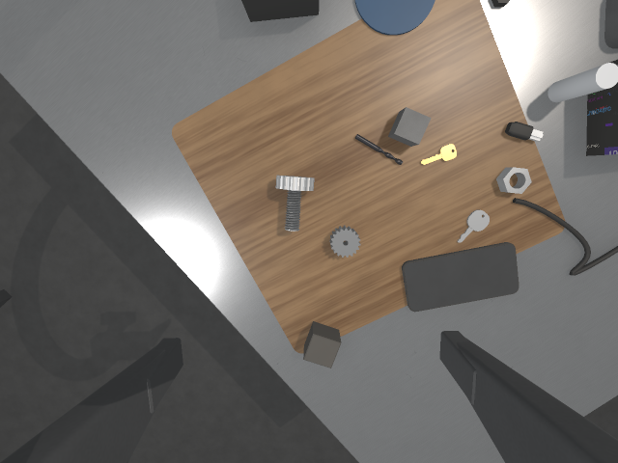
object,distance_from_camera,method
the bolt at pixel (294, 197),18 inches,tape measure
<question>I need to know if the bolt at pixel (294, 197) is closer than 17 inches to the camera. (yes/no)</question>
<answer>No.</answer>
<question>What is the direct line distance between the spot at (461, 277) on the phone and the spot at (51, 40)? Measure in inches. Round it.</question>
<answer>Approximately 27 inches.</answer>
